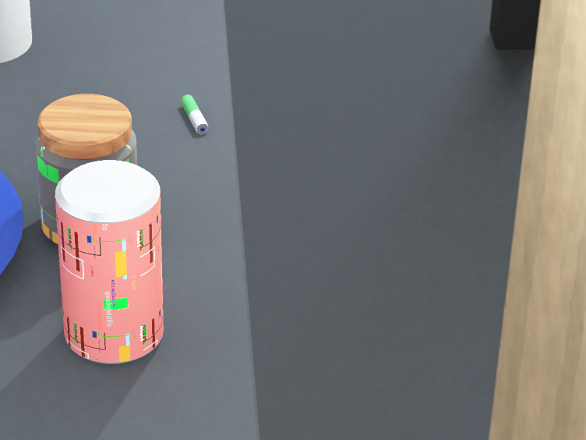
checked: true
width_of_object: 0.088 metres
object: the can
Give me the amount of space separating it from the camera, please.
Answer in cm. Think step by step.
Real span = 8.8 cm (as stated)
Edges: (59, 263), (161, 260)
Apparent span = √((161 − 59)² + (263 − 260)²) = 102 px
Focal length ≈ 1760 px
Depth = focal length × real span ÷ apparent span = 1760 × 8.8 ÷ 102 = 151.8 cm
